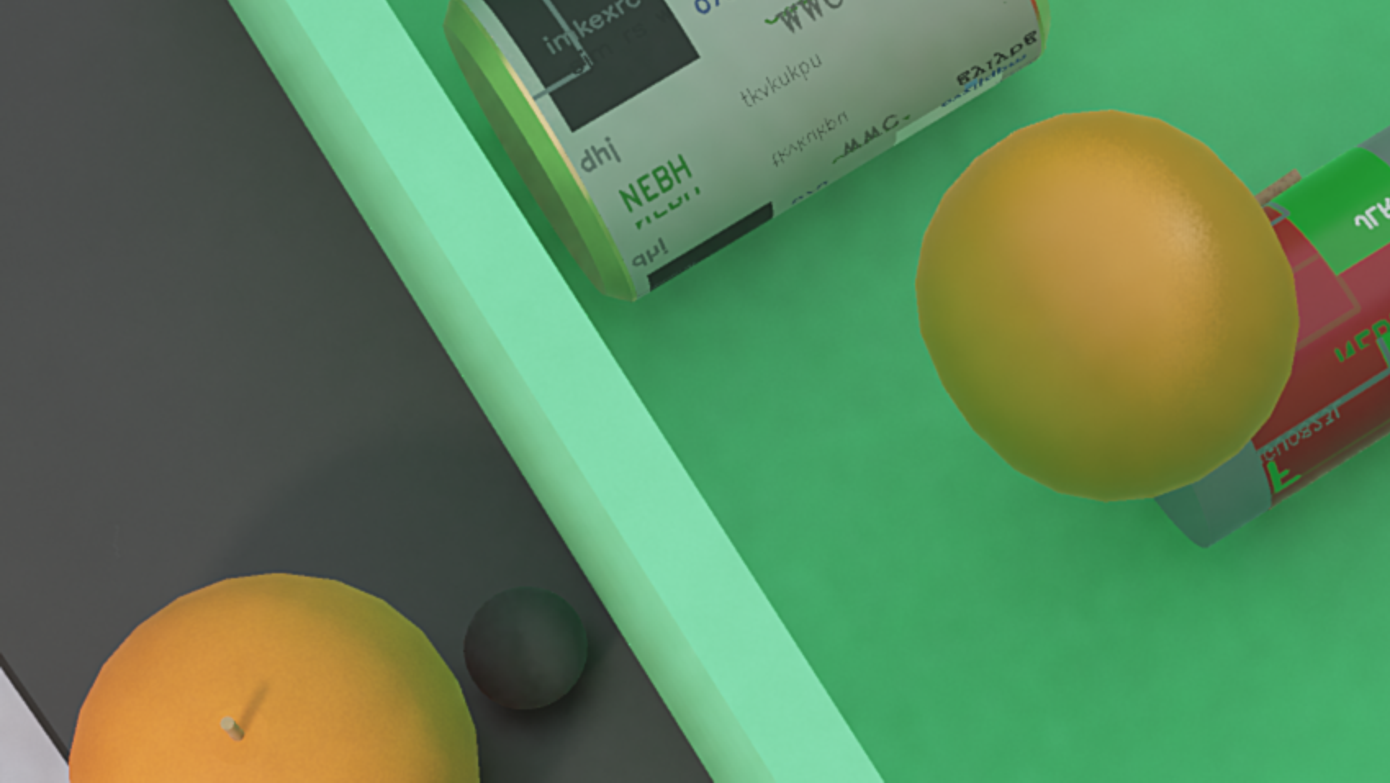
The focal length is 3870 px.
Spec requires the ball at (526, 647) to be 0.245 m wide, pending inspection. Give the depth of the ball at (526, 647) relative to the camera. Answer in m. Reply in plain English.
0.791 m.
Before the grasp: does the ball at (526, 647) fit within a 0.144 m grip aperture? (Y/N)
Y
